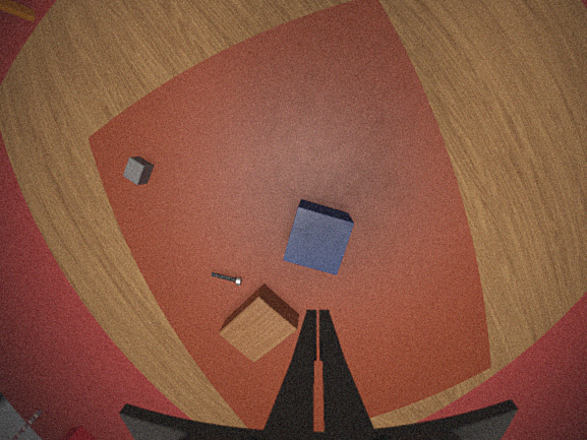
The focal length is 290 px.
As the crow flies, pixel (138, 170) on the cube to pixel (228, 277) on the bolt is 6.5 inches.
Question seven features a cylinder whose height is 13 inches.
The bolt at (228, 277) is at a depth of 13 inches.
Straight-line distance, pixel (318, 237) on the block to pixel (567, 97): 16.3 inches.
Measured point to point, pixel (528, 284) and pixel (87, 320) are 68.2 inches apart.
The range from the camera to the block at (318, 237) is 10.4 inches.
